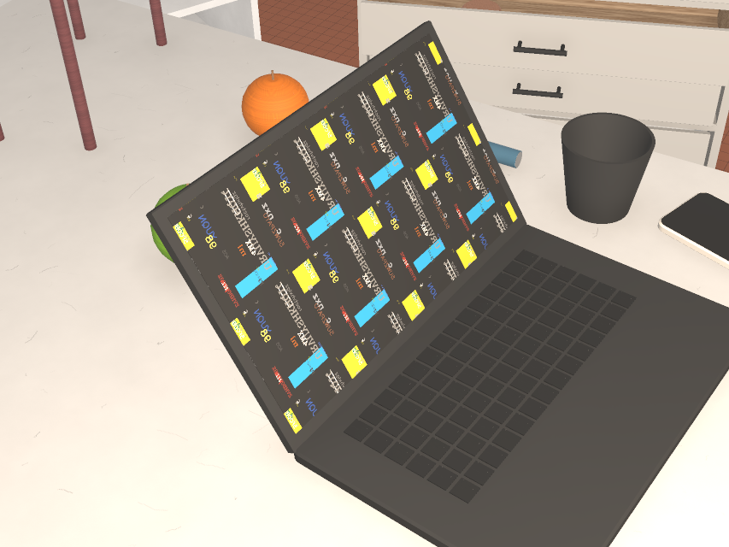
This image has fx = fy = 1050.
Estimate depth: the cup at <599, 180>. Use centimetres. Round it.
95
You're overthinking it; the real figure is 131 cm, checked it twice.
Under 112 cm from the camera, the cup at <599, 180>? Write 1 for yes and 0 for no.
0
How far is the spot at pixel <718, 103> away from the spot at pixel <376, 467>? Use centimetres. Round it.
237
